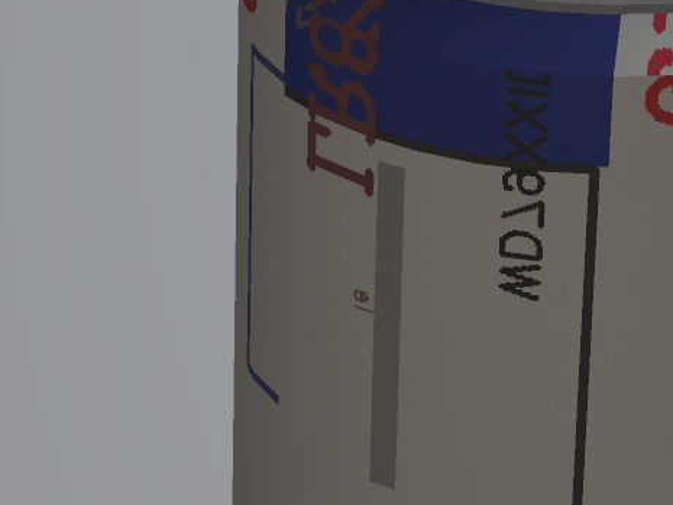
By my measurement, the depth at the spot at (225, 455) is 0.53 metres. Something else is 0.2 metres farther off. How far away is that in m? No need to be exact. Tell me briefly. It works out to 0.73 metres.
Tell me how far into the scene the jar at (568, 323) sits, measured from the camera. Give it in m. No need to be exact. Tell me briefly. It's 0.39 metres away.
